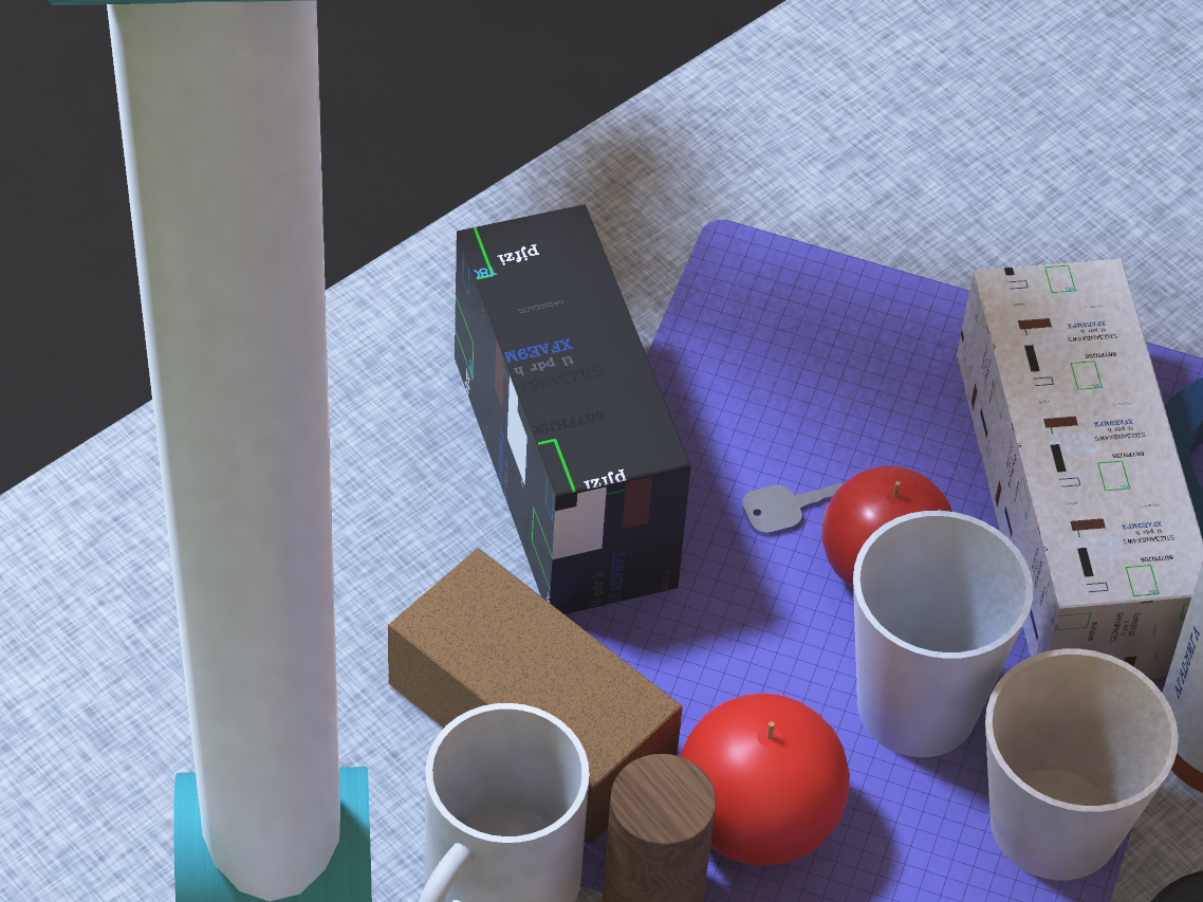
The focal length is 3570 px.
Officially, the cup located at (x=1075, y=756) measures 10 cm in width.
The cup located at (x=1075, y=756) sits 200 cm from the camera.
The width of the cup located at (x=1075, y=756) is 10 cm.
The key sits 211 cm from the camera.
